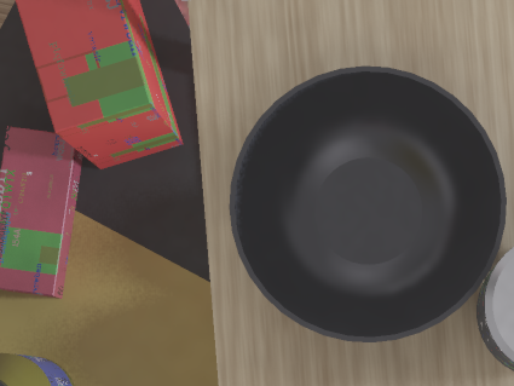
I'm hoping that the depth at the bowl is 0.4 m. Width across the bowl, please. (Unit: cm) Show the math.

Depth ≈ 123.0 cm
Endpoints: (244, 266), (490, 143)
Size in the image = √((490 − 244)² + (266 − 143)²) = 275 px
Focal length ≈ 2260 px
Actual size = depth × size in the image ÷ focal length = 123.0 × 275 ÷ 2260 = 15.0 cm
